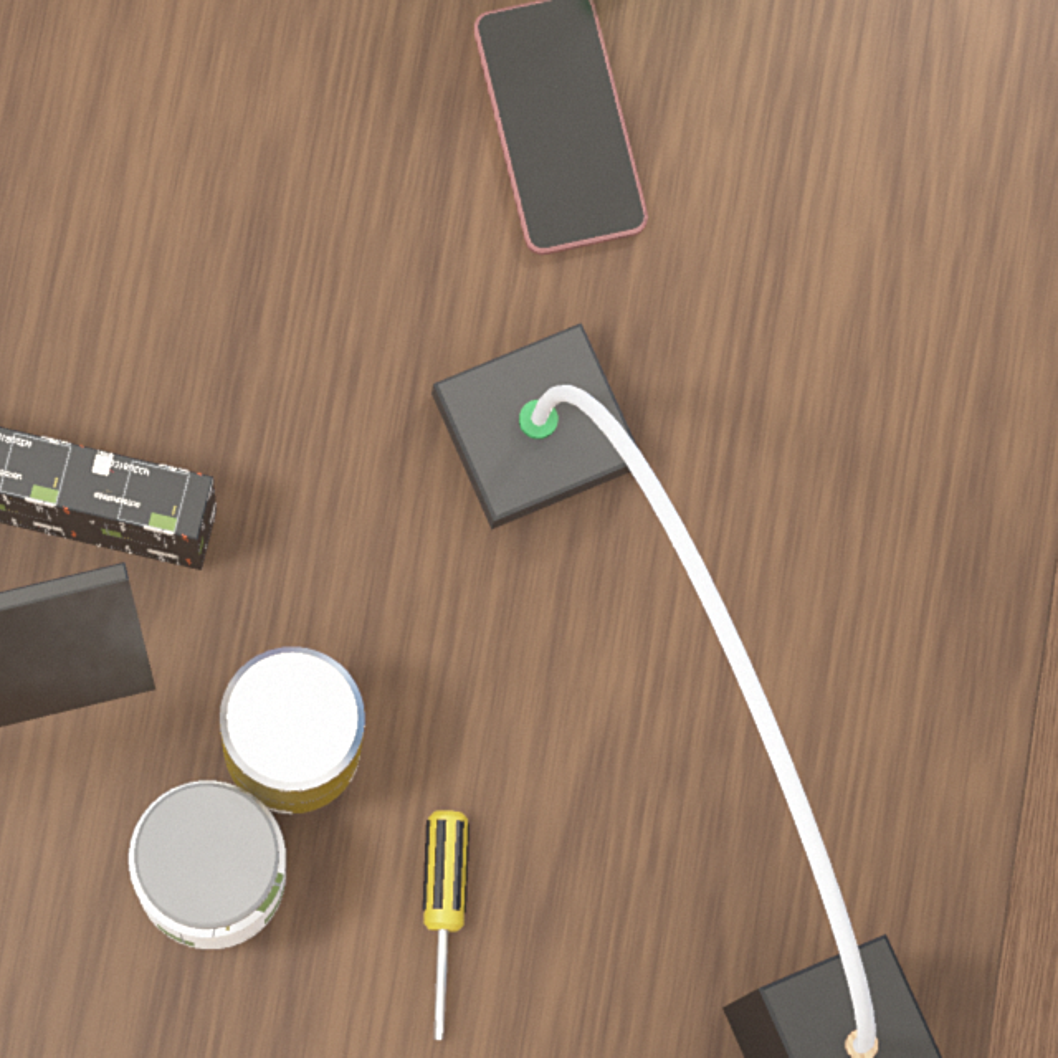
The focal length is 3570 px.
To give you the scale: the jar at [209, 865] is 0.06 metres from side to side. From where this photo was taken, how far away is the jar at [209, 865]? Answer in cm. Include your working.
True size ≈ 6.0 cm, as given
Edge pixels: (129, 864), (285, 864)
Apparent size = 285 - 129 = 156 px
Distance = focal length · true size / apparent size = 3570 · 6.0 / 156 = 137.3 cm
